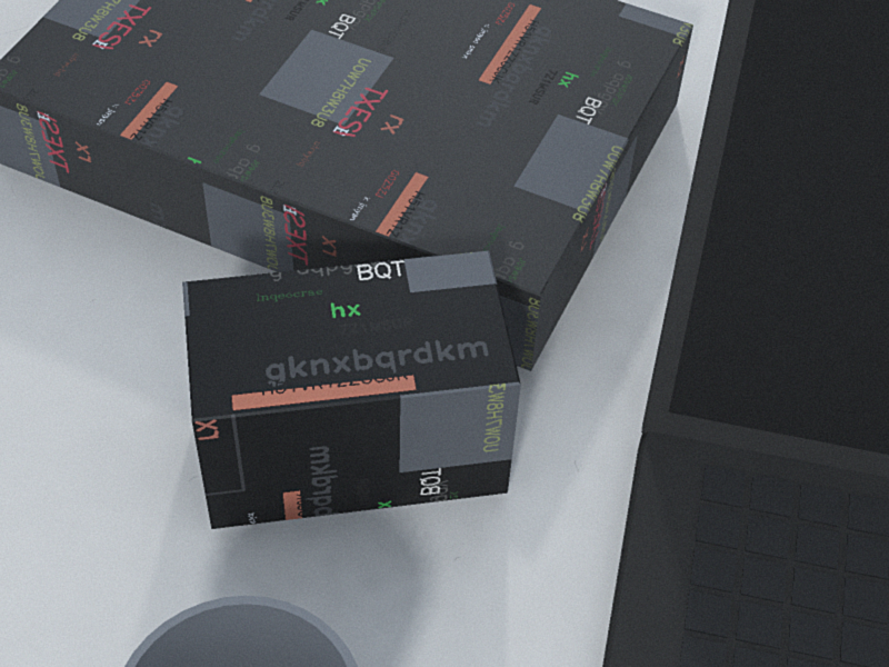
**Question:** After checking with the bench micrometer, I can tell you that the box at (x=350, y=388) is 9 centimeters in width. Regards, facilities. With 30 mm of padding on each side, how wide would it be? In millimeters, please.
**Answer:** 150

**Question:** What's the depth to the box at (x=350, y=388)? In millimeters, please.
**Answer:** 407

